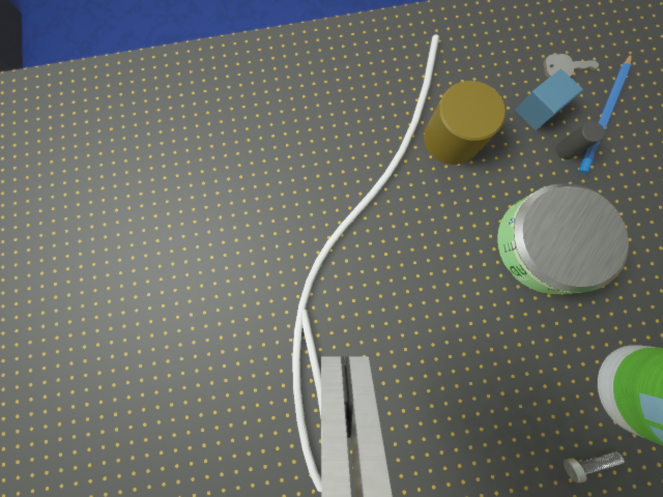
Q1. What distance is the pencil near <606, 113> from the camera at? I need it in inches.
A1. Estimated at 12.1 inches.

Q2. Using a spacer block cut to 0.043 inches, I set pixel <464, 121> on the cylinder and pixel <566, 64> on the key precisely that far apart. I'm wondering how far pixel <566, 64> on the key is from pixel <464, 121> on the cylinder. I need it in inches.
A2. I think there's been a mix-up: it looks like 5.8 inches, not 0.043 inches.

